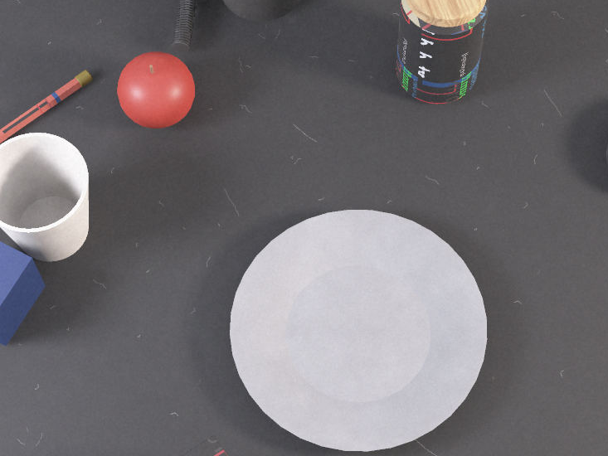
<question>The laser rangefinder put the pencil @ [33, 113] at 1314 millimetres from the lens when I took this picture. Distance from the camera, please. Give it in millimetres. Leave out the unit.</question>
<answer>1314</answer>
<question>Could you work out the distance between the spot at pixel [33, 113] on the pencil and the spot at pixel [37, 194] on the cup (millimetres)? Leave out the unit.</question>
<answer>80</answer>
